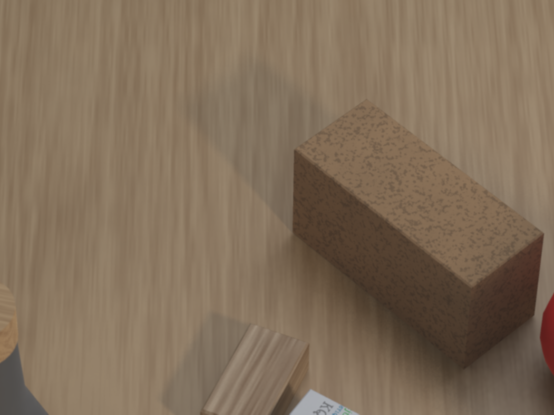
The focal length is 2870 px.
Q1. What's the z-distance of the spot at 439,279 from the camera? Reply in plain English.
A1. Maybe 1.28m.

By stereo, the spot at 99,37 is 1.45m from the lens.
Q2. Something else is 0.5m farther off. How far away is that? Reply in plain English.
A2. That would be 1.95m.

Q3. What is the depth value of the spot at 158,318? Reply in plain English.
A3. It's 1.33m away.

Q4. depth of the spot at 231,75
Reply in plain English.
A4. The depth is 1.43m.

